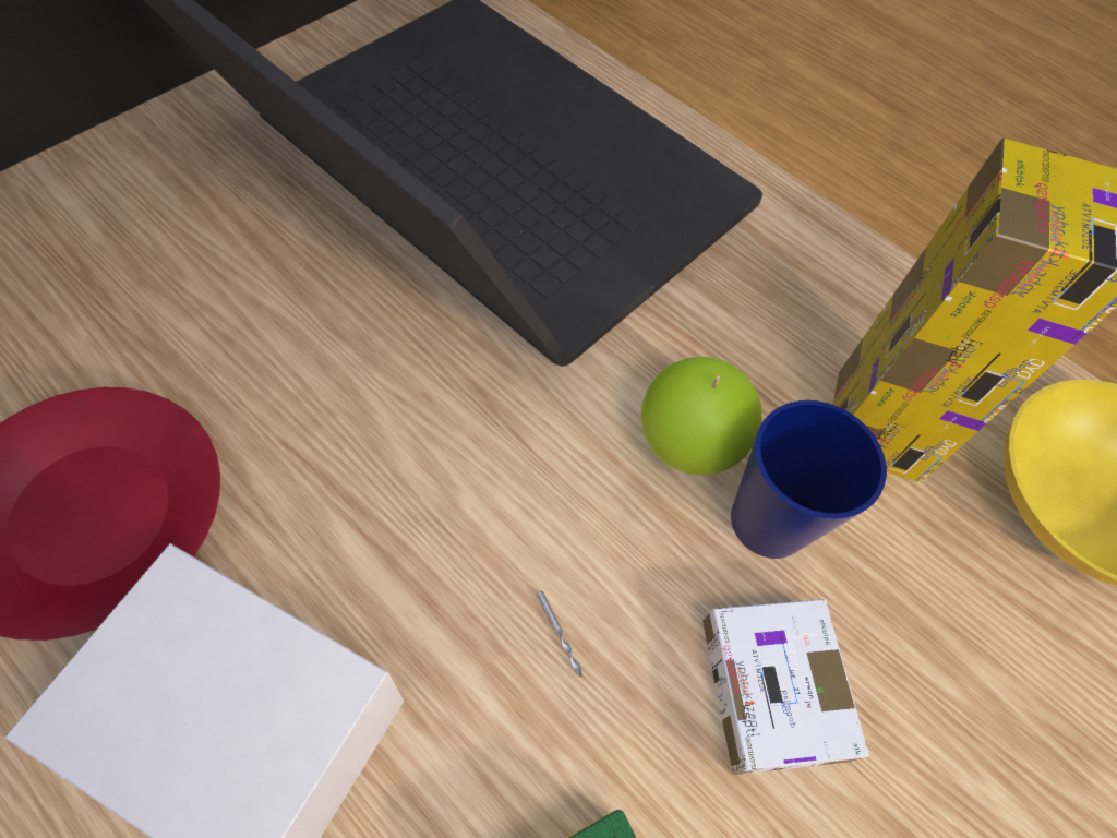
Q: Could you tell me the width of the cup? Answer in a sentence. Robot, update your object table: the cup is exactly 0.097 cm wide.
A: About 0.097 m, going by the photo. Is 0.097 cm a typo?
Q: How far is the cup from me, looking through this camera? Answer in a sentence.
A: Its depth is about 0.485 m.
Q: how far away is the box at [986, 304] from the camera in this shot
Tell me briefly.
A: 0.382 m or so.
